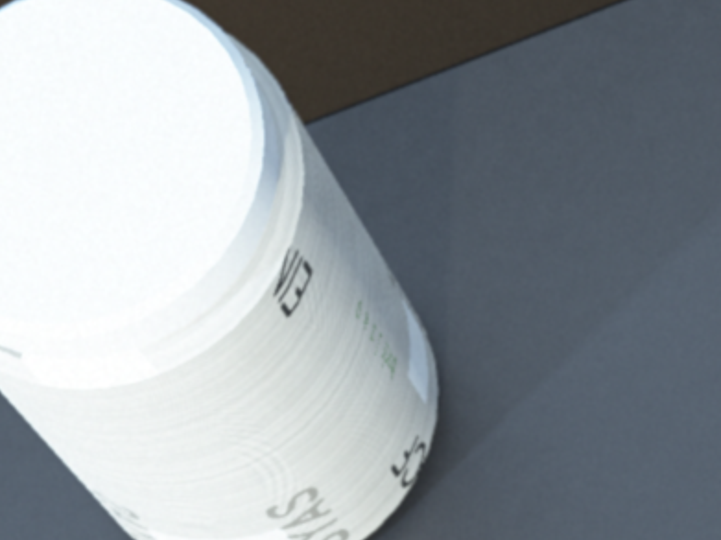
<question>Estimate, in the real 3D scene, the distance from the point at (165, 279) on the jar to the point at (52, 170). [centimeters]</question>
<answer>3.3</answer>
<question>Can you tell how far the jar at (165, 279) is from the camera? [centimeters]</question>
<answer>77.1</answer>
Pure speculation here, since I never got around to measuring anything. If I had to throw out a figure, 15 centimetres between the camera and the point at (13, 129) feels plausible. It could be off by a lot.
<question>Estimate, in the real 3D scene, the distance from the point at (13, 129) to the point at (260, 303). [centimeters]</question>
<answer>5.7</answer>
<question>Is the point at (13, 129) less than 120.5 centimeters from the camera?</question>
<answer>yes</answer>
